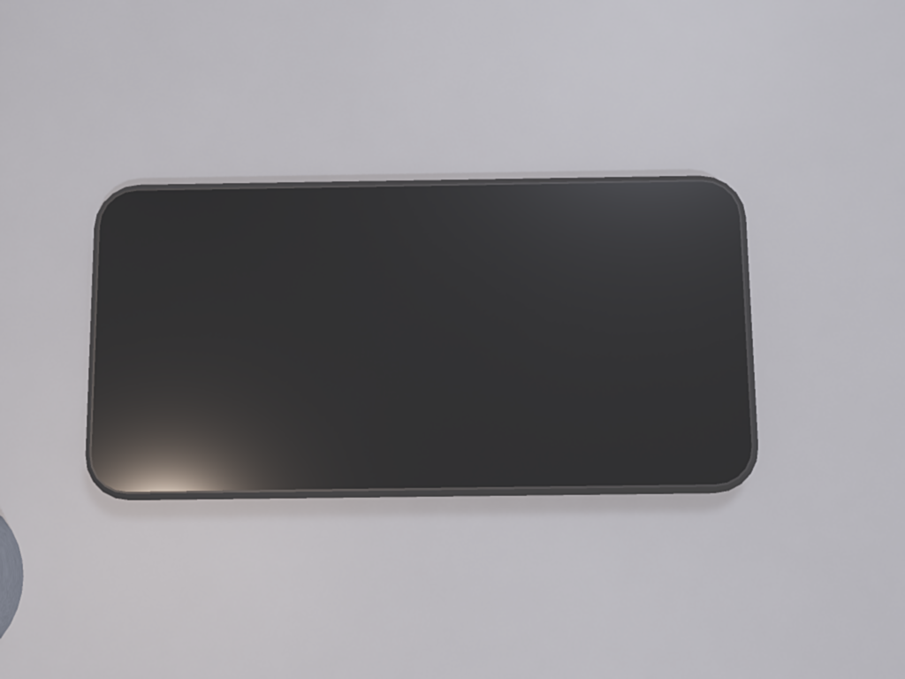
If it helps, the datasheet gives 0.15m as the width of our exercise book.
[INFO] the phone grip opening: 0.074m
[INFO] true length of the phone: 0.155m
